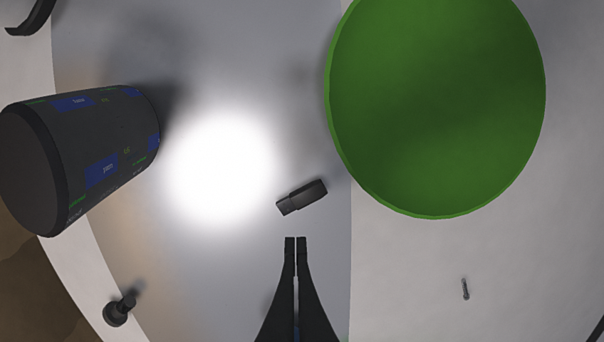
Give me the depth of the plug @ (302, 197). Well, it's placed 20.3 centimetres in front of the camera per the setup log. 20.3 centimetres
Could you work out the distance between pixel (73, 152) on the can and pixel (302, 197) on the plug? 15.2 centimetres
